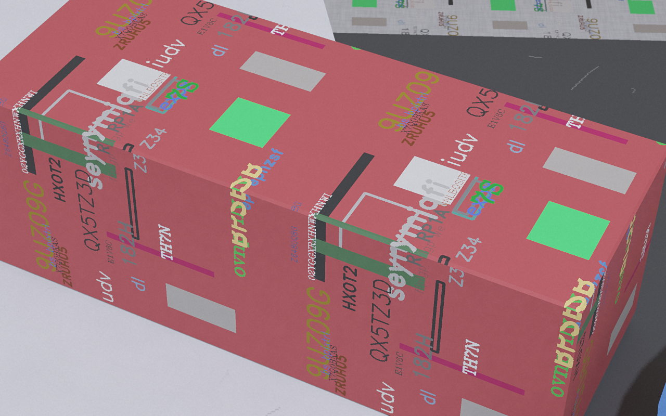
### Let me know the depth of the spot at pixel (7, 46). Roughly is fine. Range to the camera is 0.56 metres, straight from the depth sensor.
0.56 metres

